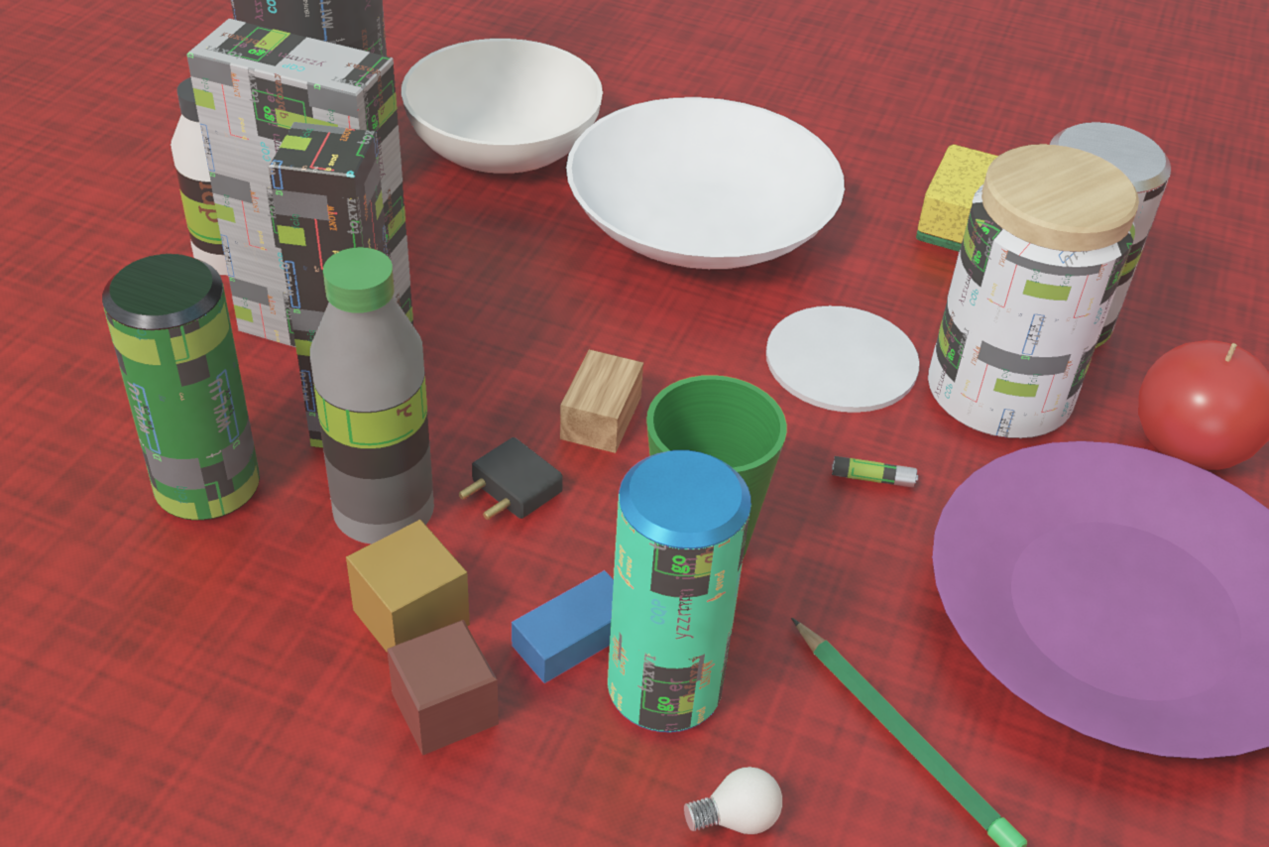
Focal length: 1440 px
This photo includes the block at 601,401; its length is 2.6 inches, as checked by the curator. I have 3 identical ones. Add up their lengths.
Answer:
7.8 inches
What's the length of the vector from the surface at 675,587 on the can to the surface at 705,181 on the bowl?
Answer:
21.9 inches
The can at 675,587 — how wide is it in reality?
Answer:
2.5 inches
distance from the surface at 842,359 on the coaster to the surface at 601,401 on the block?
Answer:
7.7 inches
